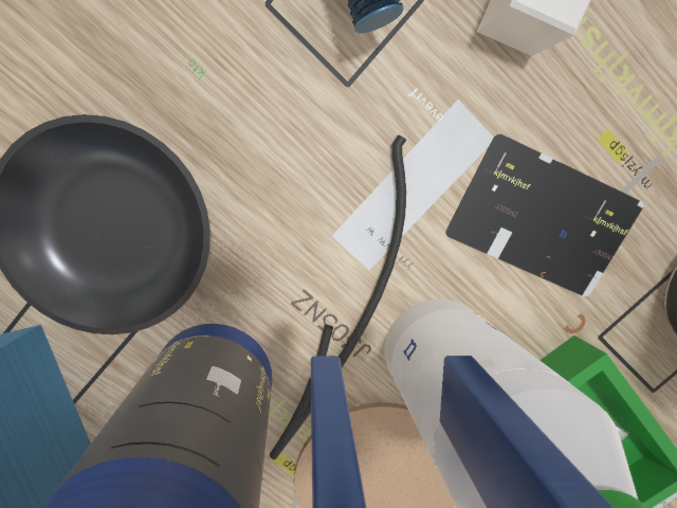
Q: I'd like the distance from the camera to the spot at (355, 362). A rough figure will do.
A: About 20 centimetres
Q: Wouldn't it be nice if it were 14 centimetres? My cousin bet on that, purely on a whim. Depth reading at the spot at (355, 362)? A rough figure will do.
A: About 20 centimetres
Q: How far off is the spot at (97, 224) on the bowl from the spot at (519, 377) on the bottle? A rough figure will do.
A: About 19 centimetres
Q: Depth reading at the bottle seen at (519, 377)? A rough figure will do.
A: About 12 centimetres
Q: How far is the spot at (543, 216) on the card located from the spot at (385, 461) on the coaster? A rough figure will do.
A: About 16 centimetres
